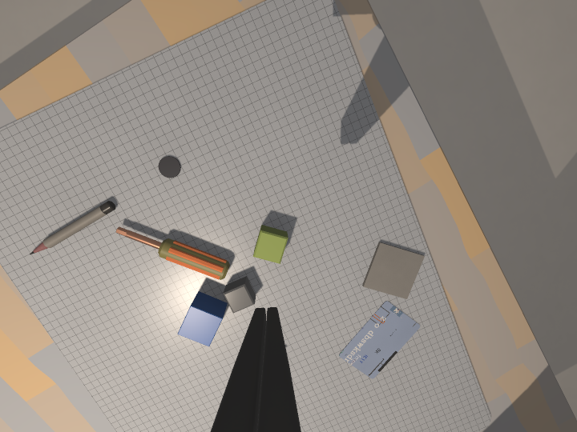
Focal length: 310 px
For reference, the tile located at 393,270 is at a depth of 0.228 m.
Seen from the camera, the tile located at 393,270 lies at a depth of 0.228 m.
